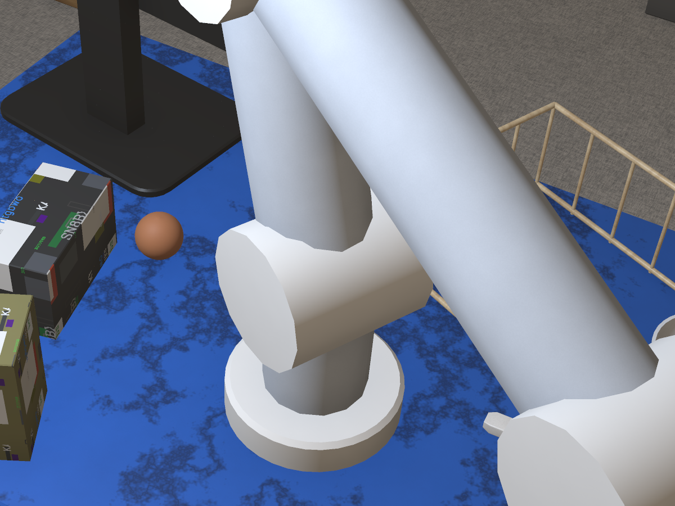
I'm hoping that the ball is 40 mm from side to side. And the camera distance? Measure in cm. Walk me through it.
Actual span ≈ 4.2 cm
Edges: (142, 218), (175, 252)
Span in pixels = √((175 - 142)² + (252 - 218)²) = 47 px
Focal length ≈ 1210 px
Depth = focal length × actual span / span in pixels = 1210 × 4.2 / 47 = 108.1 cm
